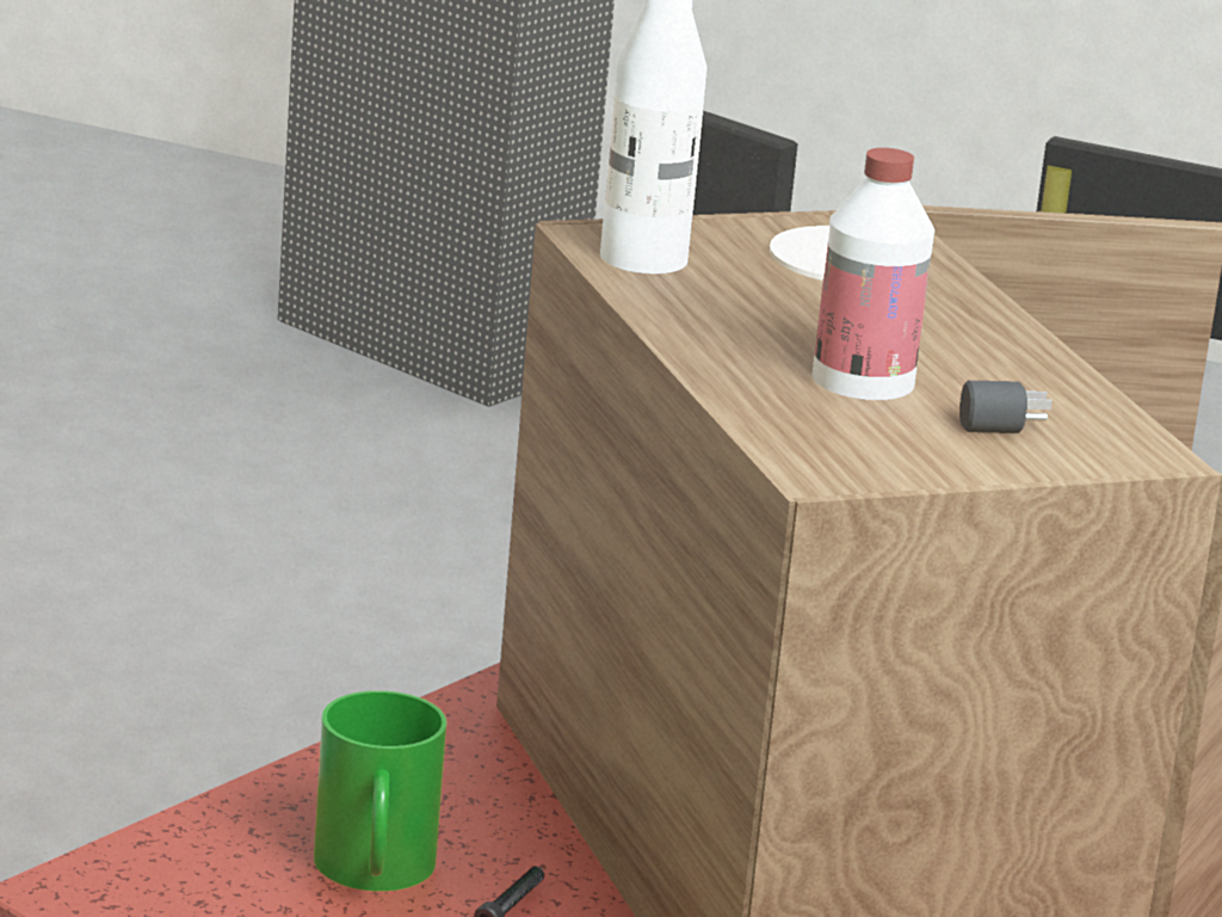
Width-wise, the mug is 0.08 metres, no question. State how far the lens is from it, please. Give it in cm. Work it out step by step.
Physical size: about 8.0 cm (from the question)
Endpoints: (317, 787), (441, 794)
Size in the image = sqrt((441 - 317)^2 + (794 - 787)^2) = 124 px
Focal length: about 3590 px
Depth = focal length * physical size / size in the image = 3590 * 8.0 / 124 = 231.6 cm
